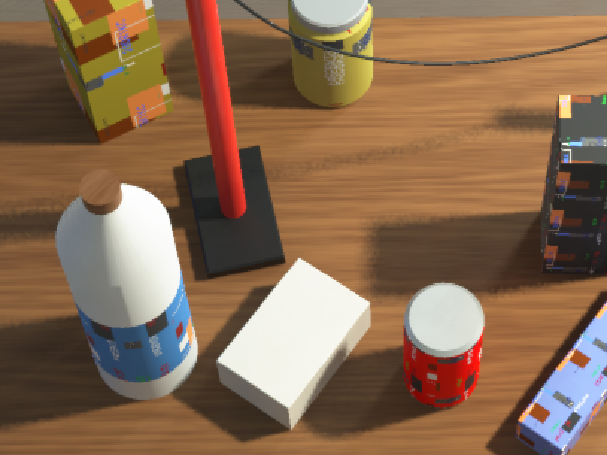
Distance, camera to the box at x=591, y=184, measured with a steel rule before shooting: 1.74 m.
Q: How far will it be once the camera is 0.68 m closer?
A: 1.06 m
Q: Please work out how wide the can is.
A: Roughly 0.07 m
